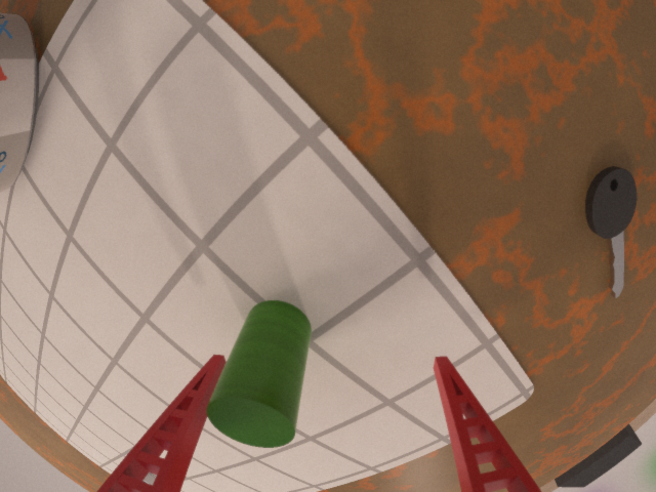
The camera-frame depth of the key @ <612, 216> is 6.7 cm.
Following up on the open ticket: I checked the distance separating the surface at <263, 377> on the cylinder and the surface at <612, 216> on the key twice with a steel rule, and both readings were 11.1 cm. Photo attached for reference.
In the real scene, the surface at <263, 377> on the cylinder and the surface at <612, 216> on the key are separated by 11.1 cm, point to point.
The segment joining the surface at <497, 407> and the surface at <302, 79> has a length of 14.2 cm.
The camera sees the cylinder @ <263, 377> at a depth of 6.2 cm.
